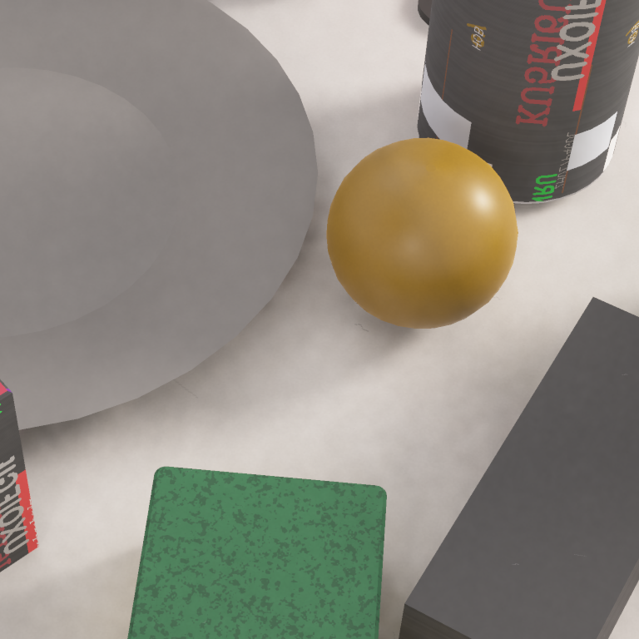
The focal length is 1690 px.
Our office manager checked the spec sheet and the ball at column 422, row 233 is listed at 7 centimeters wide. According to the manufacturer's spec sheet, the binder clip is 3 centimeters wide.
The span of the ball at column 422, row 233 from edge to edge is 7 centimeters.
